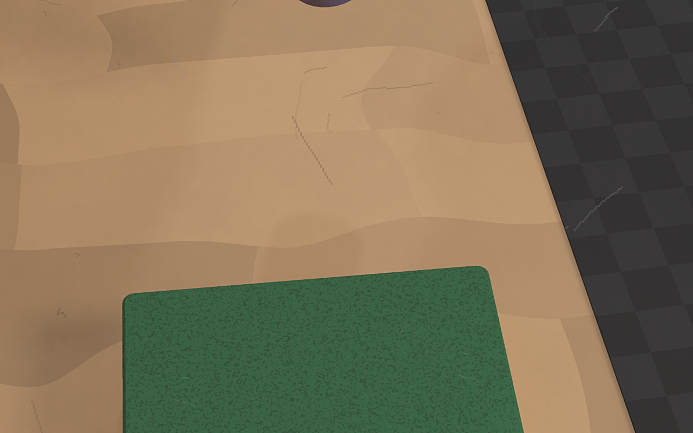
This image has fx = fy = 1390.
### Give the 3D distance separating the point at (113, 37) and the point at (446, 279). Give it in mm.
193

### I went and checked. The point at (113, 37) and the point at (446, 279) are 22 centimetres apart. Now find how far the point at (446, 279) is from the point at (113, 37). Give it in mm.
220

